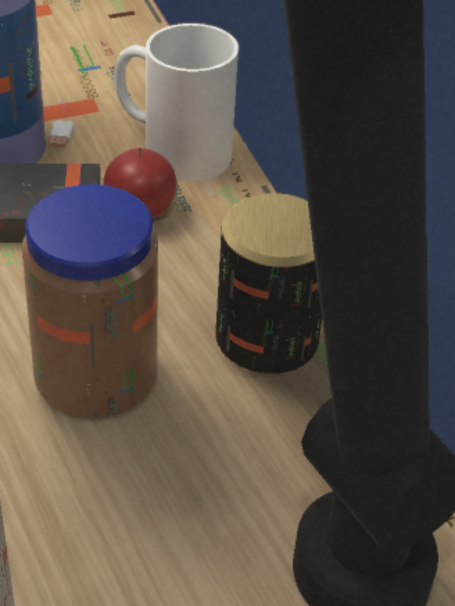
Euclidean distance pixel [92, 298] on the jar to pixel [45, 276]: 32 millimetres.
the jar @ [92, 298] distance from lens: 666 millimetres.
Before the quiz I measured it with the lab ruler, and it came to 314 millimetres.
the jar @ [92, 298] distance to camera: 314 millimetres.
